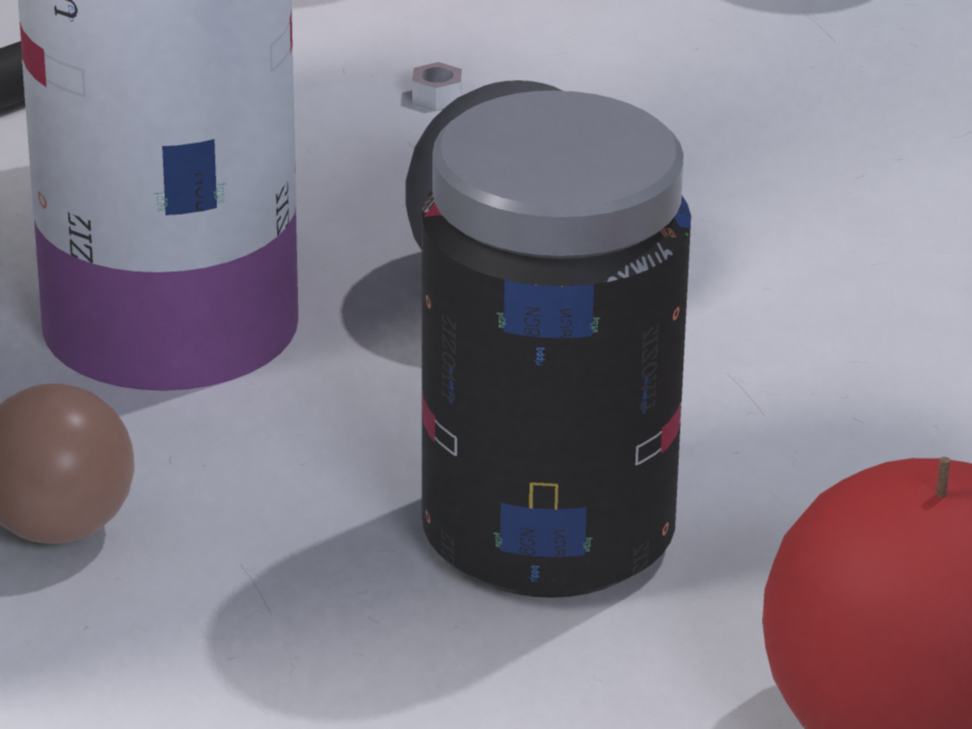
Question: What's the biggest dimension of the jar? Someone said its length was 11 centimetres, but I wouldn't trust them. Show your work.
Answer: Distance from the camera ~ 87.1 cm
Opposite edges: (538, 596), (562, 91)
Apparent size = sqrt((562 - 538)**2 + (596 - 91)**2) = 506 px
Focal length ~ 3360 px
True size = distance from the camera * apparent size / focal length = 87.1 * 506 / 3360 = 13.1 cm
